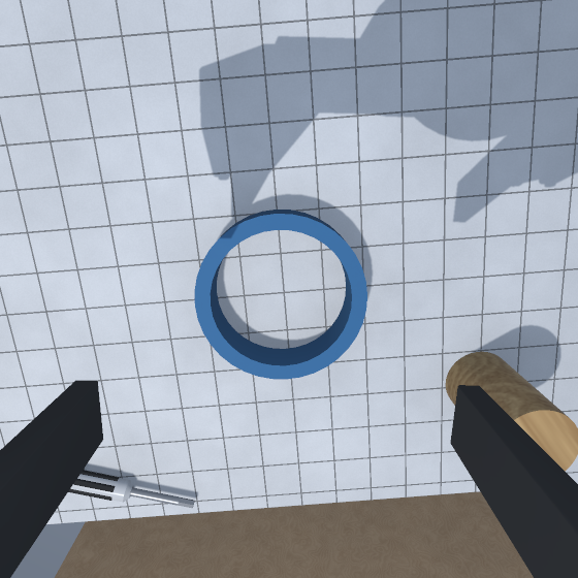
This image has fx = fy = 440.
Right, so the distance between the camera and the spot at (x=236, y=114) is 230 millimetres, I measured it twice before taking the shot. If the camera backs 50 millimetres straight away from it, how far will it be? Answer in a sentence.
That comes to 280 millimetres.
